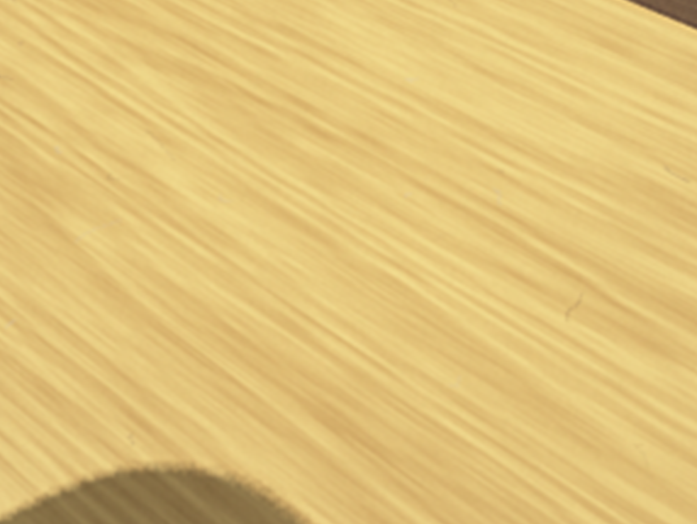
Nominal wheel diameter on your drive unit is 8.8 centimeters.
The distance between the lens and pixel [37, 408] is 27.1 centimeters.
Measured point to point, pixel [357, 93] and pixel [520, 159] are 4.9 centimeters apart.
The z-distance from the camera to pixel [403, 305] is 27 centimeters.
